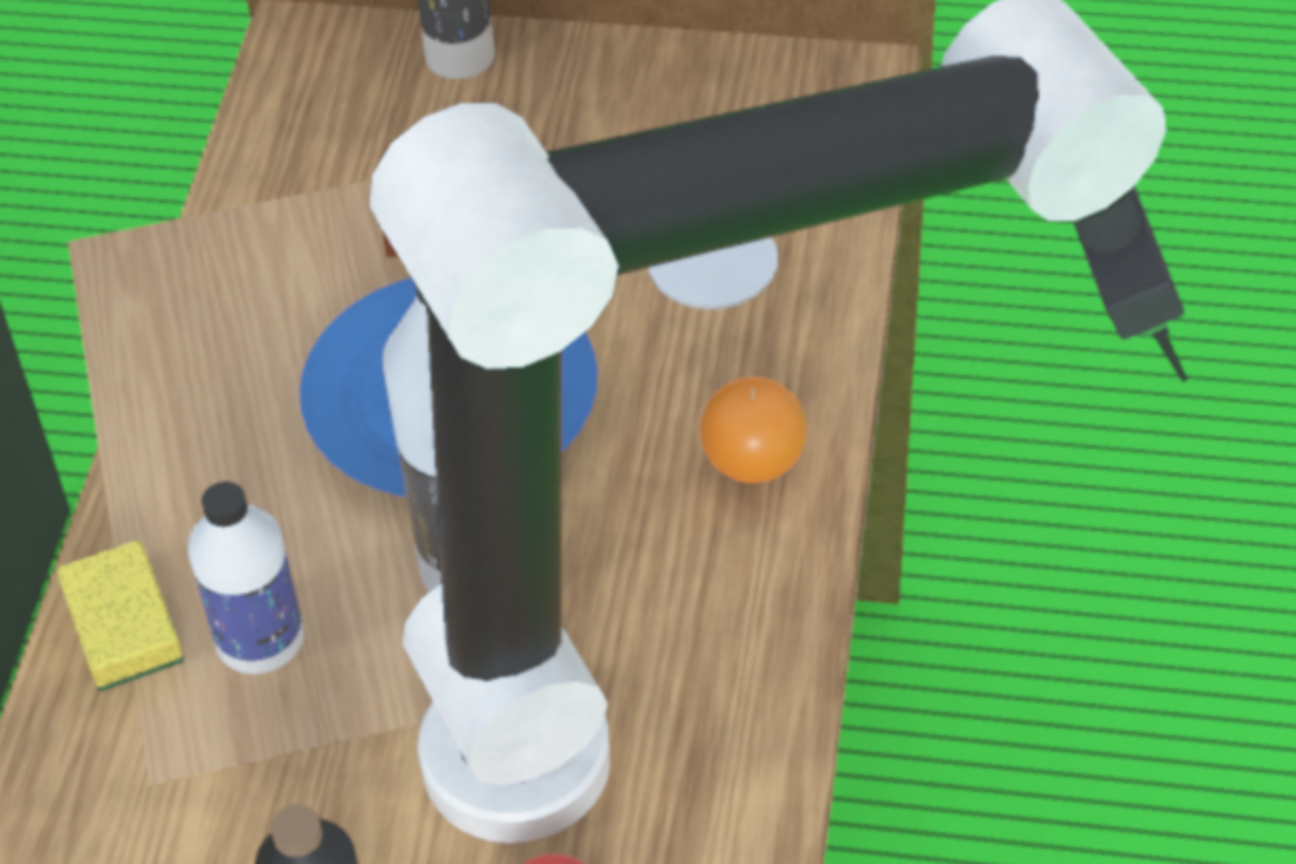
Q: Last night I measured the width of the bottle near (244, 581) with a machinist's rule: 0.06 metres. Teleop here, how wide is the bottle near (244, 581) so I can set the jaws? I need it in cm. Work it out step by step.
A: Physical span = 6.0 cm, as given
So the width is 6.0 cm.
